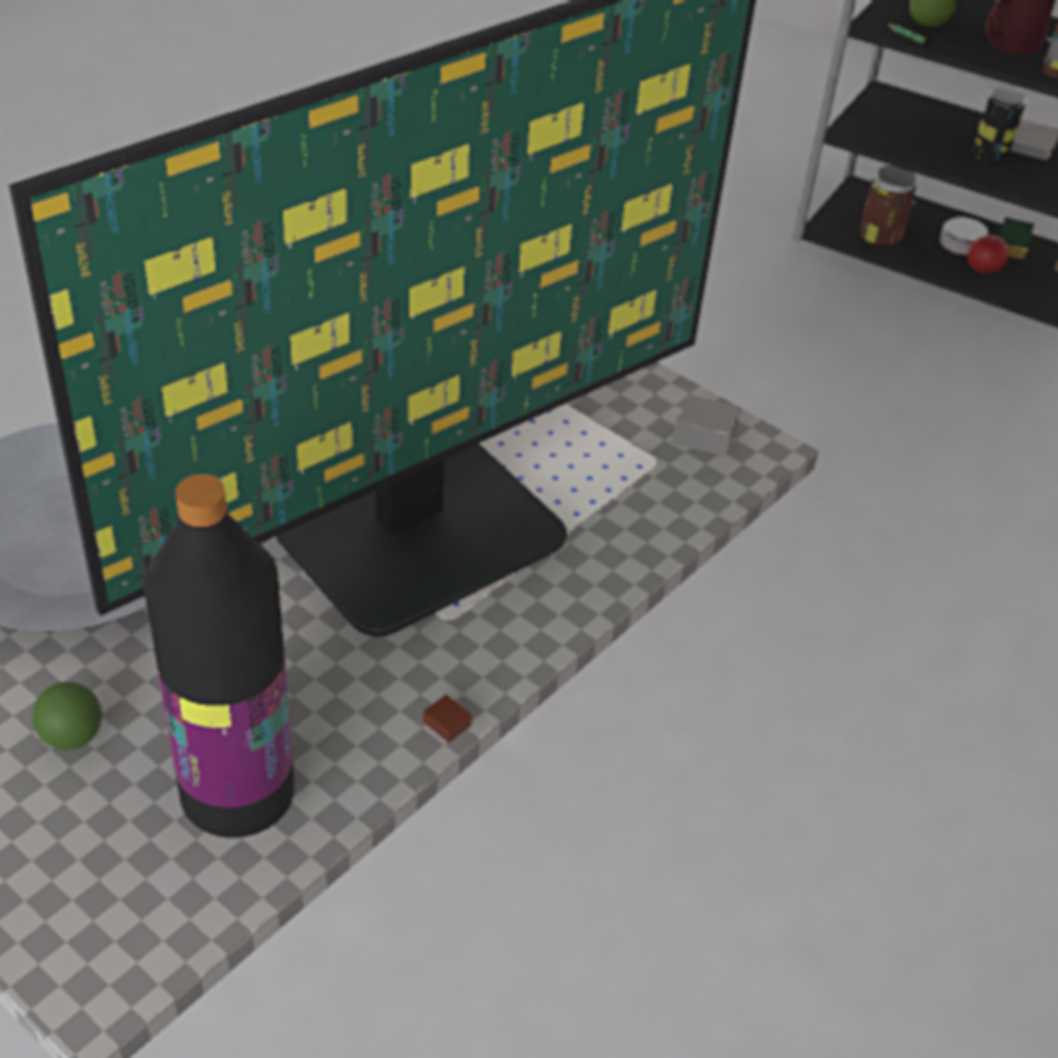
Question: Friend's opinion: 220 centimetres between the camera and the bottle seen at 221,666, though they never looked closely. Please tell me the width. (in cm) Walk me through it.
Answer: Depth ≈ 102.9 cm
Endpoints: (156, 661), (283, 651)
Apparent size = √((283 - 156)² + (661 - 651)²) = 127 px
Focal length ≈ 1550 px
Real size = depth × apparent size / focal length = 102.9 × 127 / 1550 = 8.4 cm
